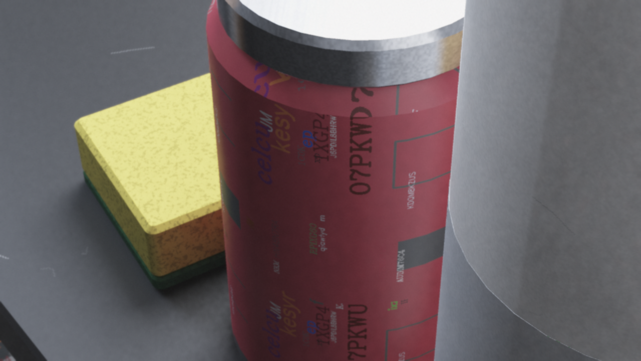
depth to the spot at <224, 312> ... 0.434 meters.
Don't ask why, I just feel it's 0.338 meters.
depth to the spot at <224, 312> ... 0.434 meters.
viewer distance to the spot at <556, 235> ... 0.207 meters.
